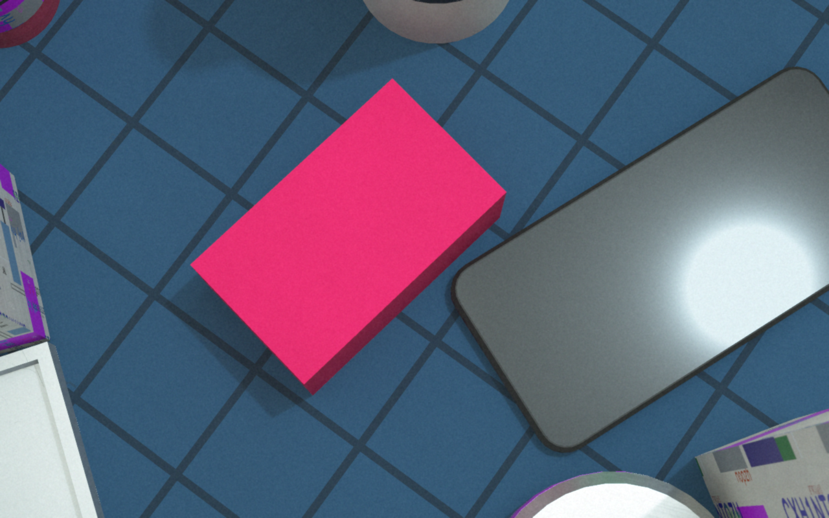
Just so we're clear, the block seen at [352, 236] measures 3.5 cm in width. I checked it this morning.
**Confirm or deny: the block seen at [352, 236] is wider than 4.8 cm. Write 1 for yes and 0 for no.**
0

